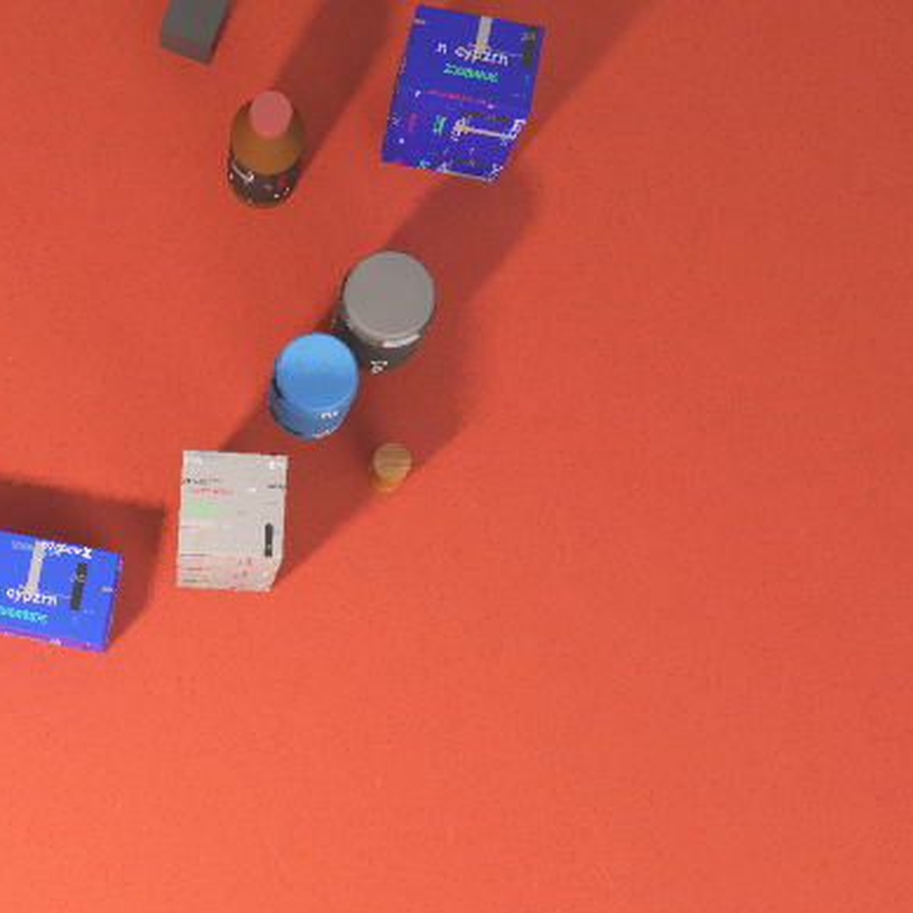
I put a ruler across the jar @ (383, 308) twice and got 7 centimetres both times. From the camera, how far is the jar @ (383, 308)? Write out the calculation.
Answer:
Actual size ≈ 7.0 cm (your figure)
Endpoints: (338, 295), (427, 325)
Apparent size = sqrt((427 - 338)^2 + (325 - 295)^2) = 94 px
Focal length ≈ 2190 px
Distance from the camera = focal length * actual size / apparent size = 2190 * 7.0 / 94 = 163.1 cm
